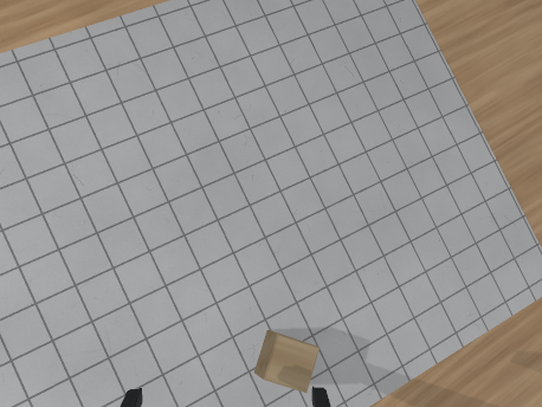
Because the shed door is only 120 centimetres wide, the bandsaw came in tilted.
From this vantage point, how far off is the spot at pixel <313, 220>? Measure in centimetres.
25 centimetres
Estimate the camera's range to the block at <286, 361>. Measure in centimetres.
21.3 centimetres
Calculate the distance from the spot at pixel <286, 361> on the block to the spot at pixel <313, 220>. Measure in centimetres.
7.2 centimetres
